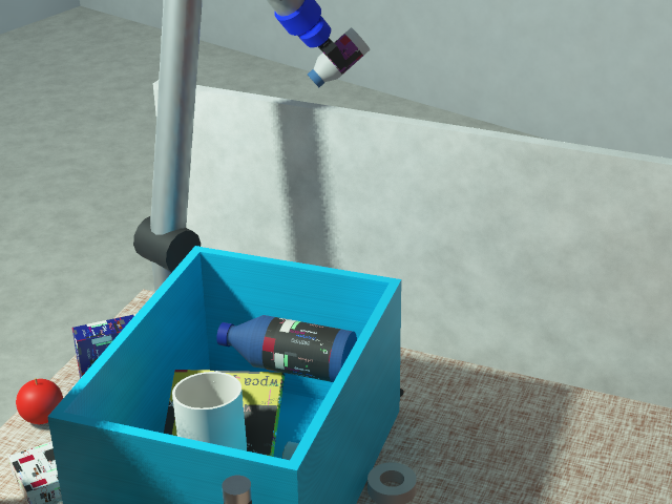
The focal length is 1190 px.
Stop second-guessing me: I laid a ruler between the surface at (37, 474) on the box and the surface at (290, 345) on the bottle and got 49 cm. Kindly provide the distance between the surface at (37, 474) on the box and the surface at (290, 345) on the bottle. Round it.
49 cm

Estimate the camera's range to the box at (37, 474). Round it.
About 201 cm

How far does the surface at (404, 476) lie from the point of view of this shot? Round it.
About 201 cm

